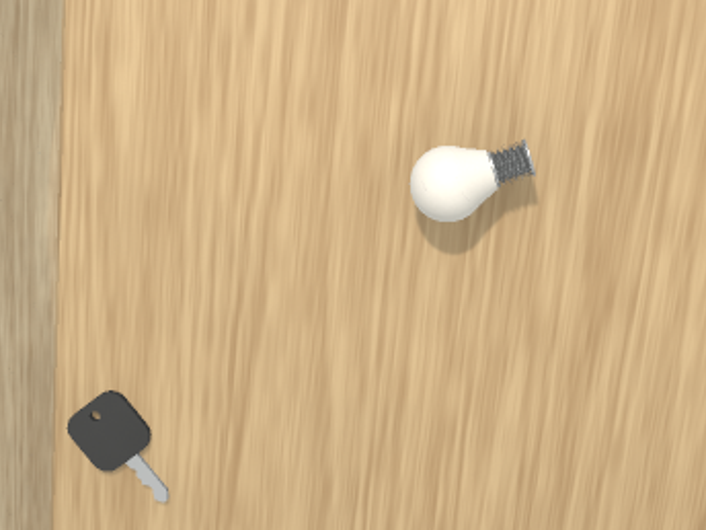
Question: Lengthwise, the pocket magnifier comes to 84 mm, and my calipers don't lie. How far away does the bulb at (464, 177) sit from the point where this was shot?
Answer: Looks like 355 mm.

